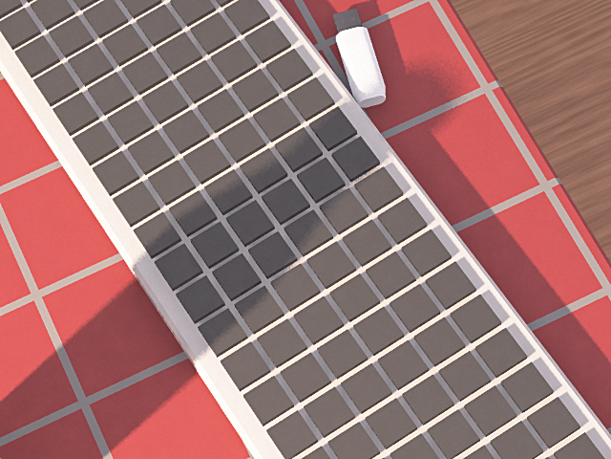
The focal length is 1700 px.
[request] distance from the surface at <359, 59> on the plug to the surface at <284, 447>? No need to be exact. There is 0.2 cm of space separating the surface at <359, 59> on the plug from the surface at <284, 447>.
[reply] That 0.2 cm doesn't fit this picture. I'd estimate 0.2 metres.
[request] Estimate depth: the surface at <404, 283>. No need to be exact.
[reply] 0.75 metres.
